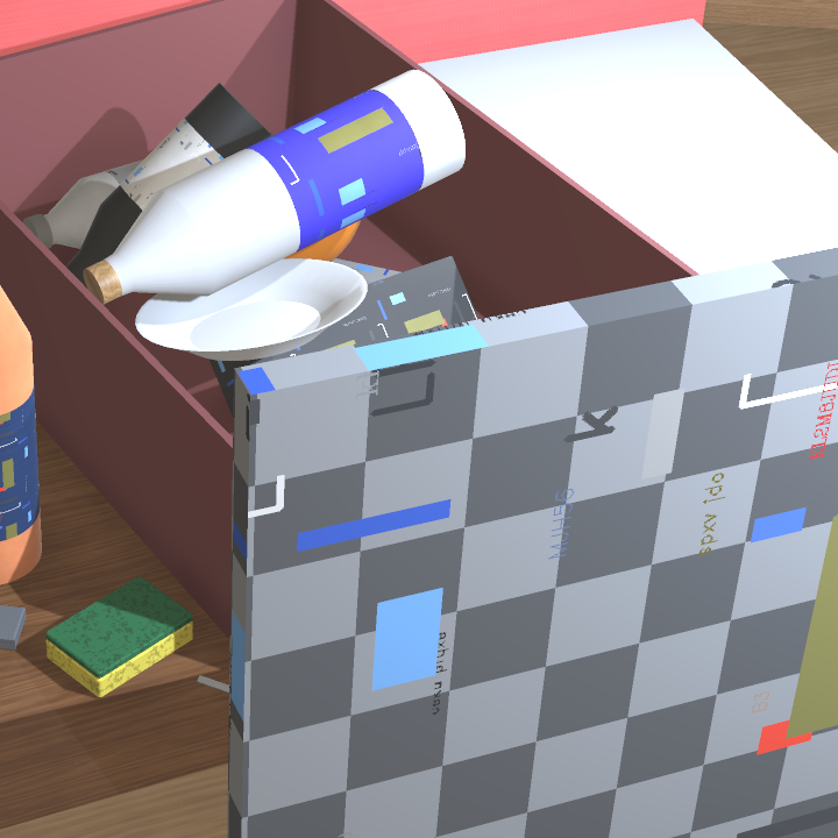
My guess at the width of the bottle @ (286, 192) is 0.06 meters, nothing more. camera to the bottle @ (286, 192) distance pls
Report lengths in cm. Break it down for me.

True size ~ 8.6 cm
Edge pixels: (246, 148), (296, 250)
Size in pixels = sqrt((296 - 246)**2 + (250 - 148)**2) = 114 px
Focal length ~ 2370 px
Distance from the camera = focal length * true size / size in pixels = 2370 * 8.6 / 114 = 178.8 cm
